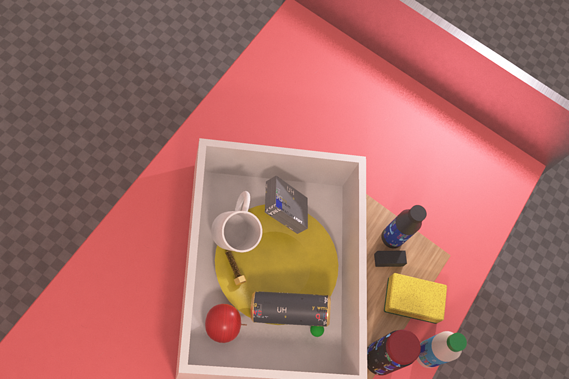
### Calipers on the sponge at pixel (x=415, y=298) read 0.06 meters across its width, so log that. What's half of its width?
0.03 meters

